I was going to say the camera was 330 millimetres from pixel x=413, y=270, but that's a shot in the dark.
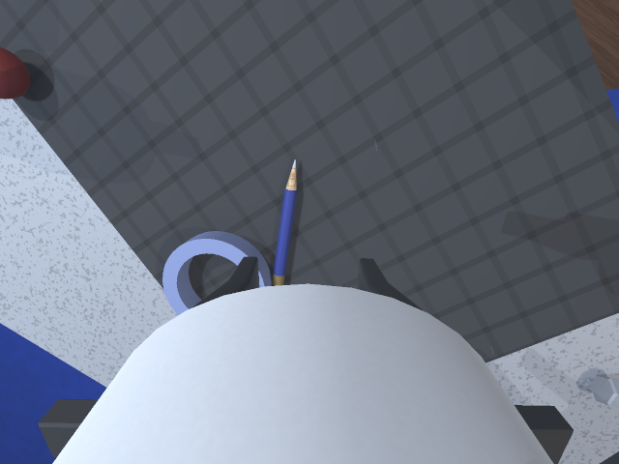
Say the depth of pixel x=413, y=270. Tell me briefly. The z-distance from the camera to pixel x=413, y=270 is 300 millimetres.
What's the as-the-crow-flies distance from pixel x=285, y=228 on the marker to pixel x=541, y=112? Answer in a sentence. In the real scene, pixel x=285, y=228 on the marker and pixel x=541, y=112 are separated by 230 millimetres, point to point.
